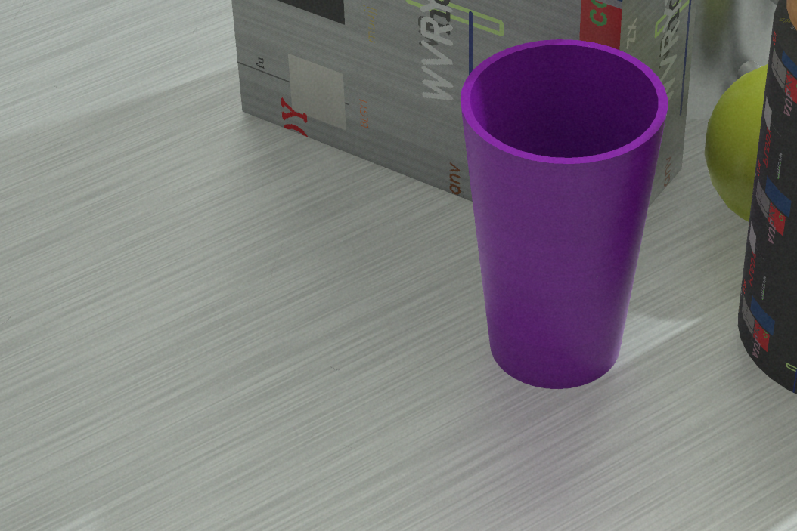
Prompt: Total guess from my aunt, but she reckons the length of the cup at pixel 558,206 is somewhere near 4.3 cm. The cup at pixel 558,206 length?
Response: 11.7 cm

